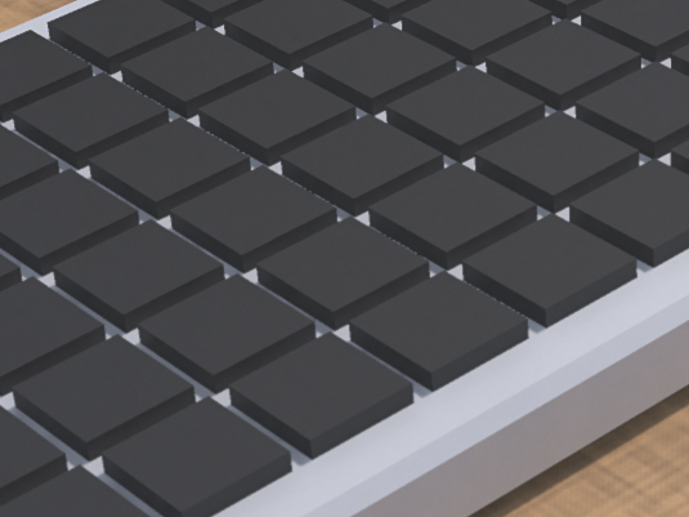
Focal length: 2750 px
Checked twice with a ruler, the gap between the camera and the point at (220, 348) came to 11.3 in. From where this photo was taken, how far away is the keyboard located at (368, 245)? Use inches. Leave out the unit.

11.9

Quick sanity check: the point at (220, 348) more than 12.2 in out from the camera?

Nope

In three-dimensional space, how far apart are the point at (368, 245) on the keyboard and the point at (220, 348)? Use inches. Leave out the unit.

0.9

